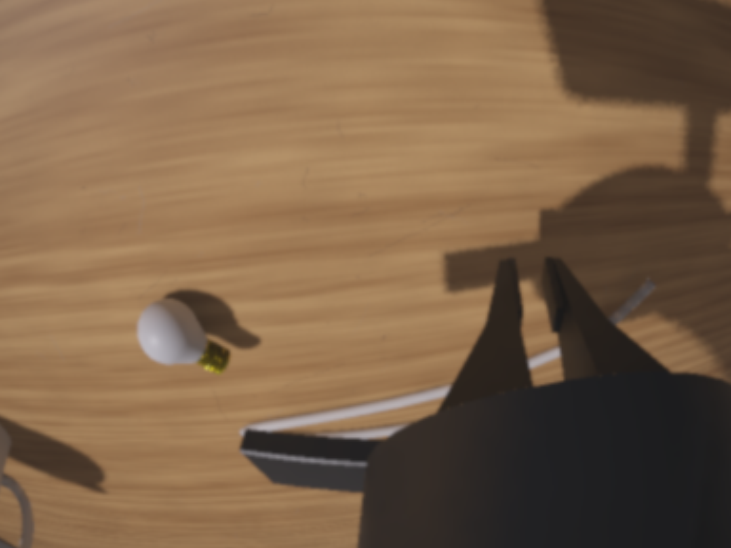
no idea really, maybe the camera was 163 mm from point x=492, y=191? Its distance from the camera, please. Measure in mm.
146
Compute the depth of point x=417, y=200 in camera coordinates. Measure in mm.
145
